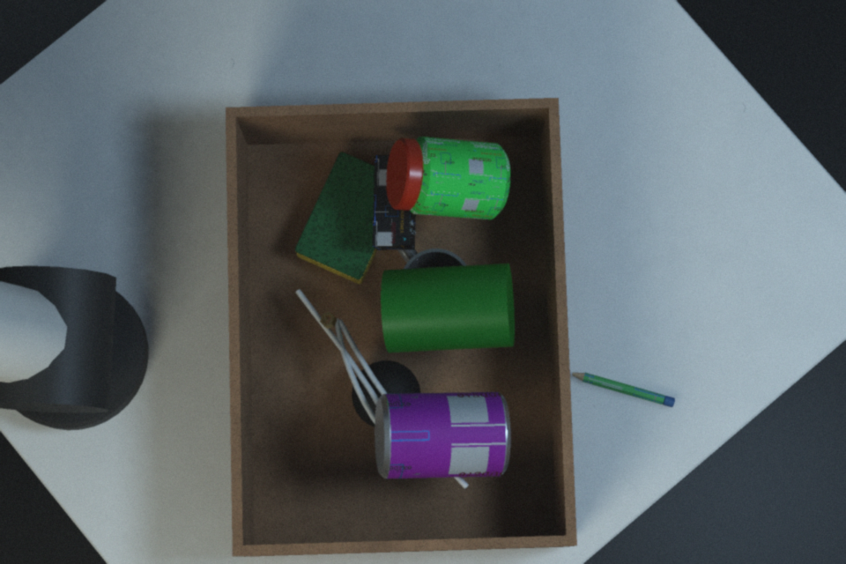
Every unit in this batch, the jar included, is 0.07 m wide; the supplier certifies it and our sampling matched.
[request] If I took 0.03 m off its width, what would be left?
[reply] 0.04 m
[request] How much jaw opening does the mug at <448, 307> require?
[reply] 0.07 m
